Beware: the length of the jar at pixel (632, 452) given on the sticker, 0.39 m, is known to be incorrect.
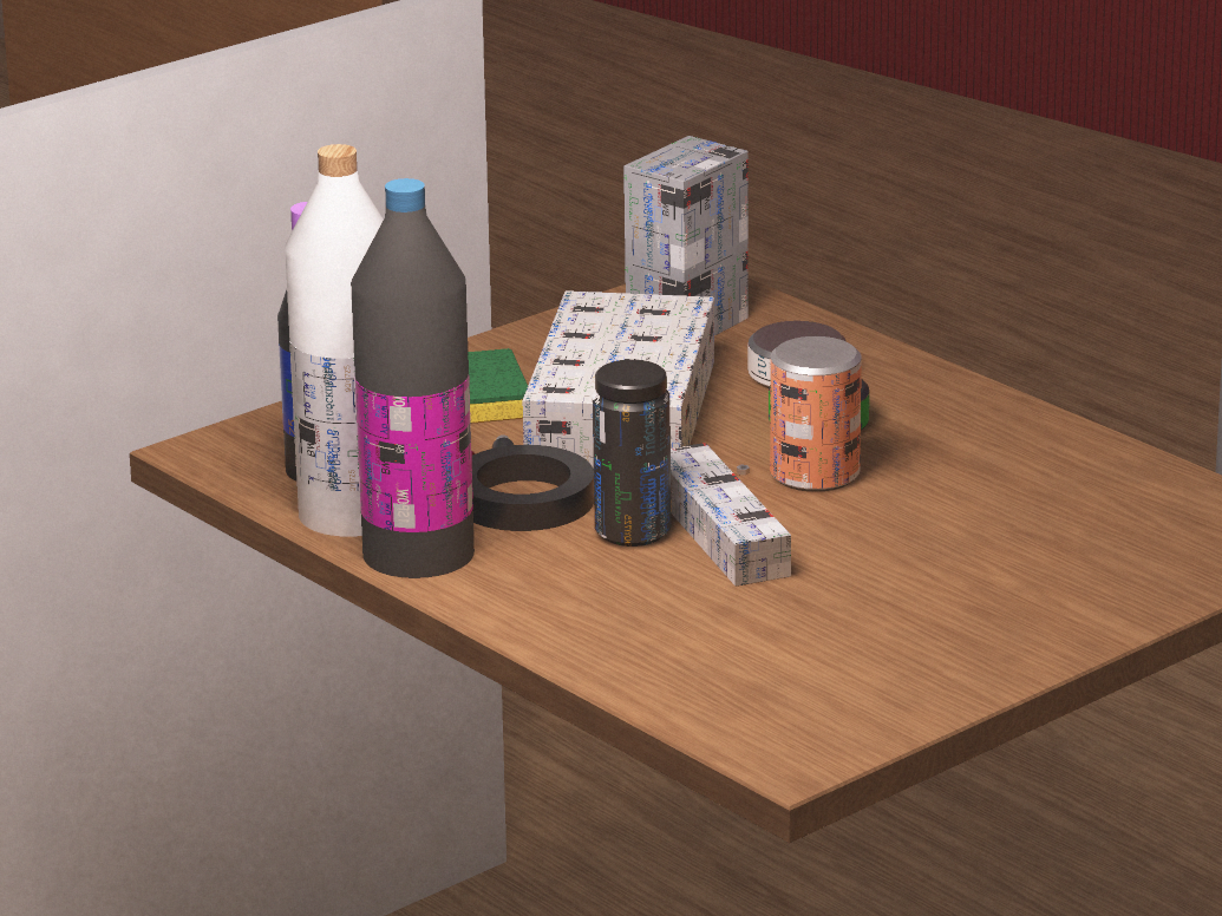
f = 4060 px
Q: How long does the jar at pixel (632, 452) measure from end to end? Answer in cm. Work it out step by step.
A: Depth ≈ 320.7 cm
Edge pixels: (631, 359), (631, 545)
Span in the image = 545 - 359 = 186 px
Real span = depth × span in the image / focal length = 320.7 × 186 / 4060 = 14.7 cm
